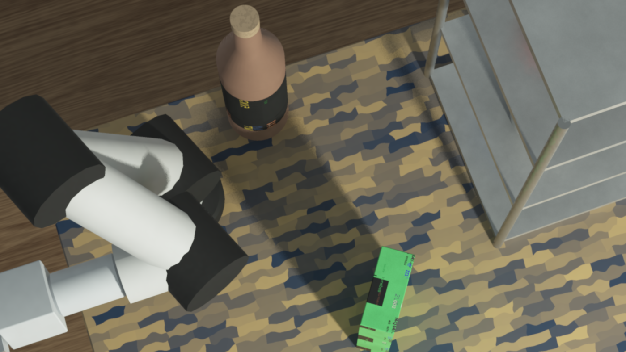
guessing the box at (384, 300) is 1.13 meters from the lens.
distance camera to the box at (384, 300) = 1.45 meters
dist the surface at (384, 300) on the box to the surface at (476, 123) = 0.32 meters
